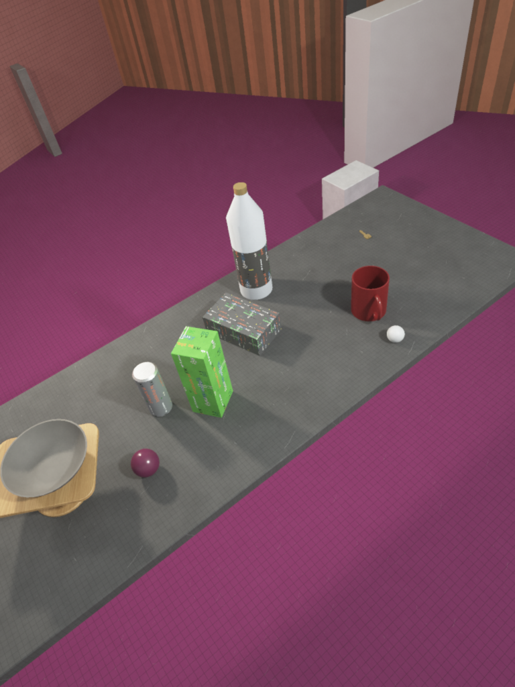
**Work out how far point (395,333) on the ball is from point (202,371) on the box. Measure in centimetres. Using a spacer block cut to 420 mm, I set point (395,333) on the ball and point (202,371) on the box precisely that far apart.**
42 centimetres

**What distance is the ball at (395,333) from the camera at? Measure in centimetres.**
103.5 centimetres

